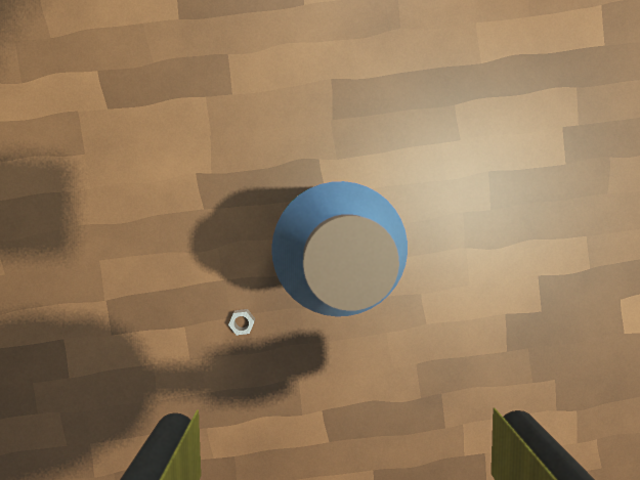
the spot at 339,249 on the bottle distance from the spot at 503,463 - 79 millimetres
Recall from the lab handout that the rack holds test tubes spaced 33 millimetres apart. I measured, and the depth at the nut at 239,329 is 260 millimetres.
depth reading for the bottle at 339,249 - 141 millimetres
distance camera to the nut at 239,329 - 260 millimetres
